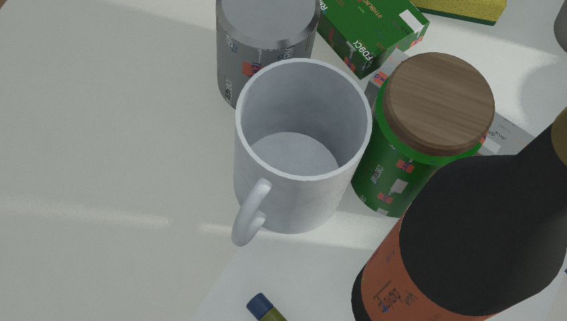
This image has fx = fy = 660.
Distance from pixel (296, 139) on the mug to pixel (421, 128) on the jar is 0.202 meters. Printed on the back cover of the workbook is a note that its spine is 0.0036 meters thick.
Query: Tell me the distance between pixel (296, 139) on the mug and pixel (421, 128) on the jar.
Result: 0.202 meters
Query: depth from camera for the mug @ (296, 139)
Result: 0.726 meters
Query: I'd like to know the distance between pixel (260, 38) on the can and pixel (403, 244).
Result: 0.243 meters
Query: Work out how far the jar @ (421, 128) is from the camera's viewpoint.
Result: 0.551 meters
